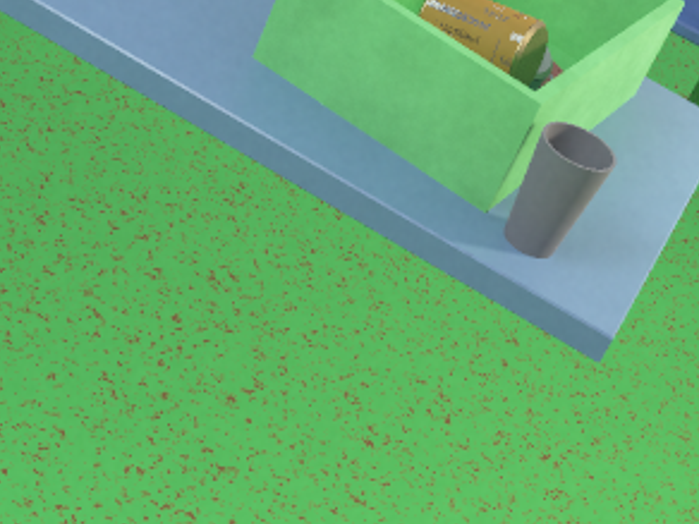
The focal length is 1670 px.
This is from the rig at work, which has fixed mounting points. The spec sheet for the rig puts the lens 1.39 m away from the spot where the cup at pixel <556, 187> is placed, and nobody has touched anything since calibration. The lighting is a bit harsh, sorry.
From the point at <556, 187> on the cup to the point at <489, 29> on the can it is 0.21 m.
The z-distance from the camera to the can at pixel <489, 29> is 1.52 m.
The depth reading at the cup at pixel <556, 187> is 1.39 m.
